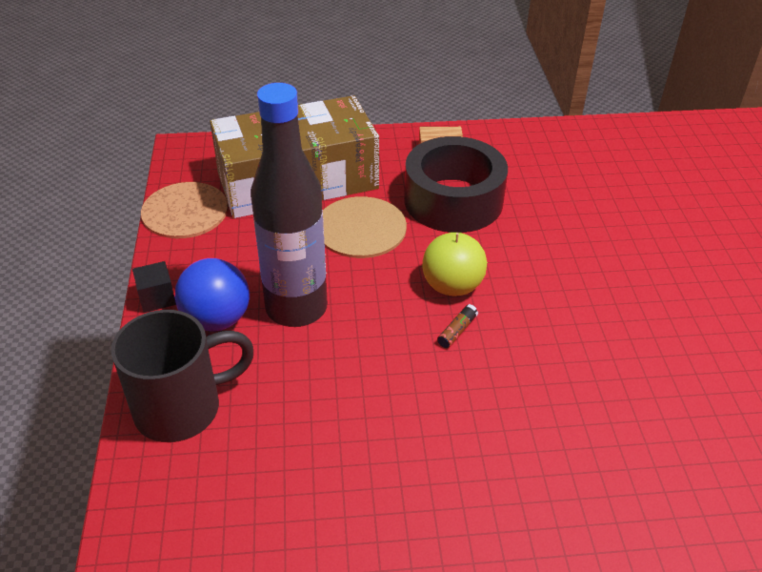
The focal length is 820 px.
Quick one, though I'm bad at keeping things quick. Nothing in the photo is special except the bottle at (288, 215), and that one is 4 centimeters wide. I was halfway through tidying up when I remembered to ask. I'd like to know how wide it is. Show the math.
Actual size ≈ 4.0 cm, as given
There's nothing to calculate: the width is 4.0 cm.
